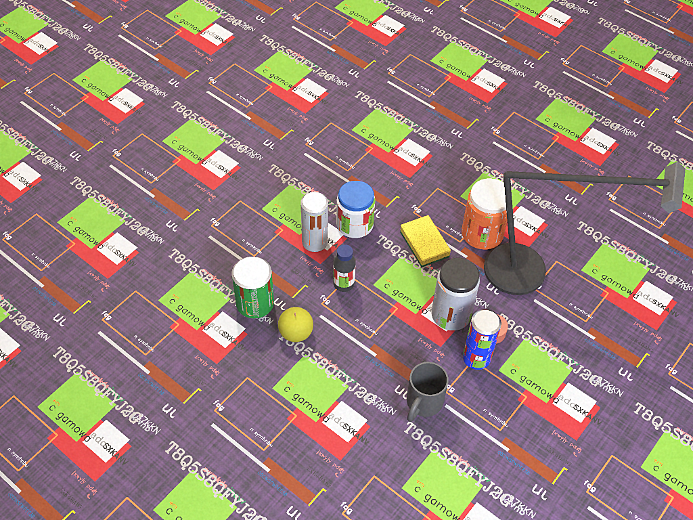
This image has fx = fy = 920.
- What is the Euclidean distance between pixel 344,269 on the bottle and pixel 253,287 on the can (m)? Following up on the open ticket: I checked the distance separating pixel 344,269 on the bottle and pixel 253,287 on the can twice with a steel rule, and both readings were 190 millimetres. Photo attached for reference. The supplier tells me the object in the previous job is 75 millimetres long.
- 0.19 m
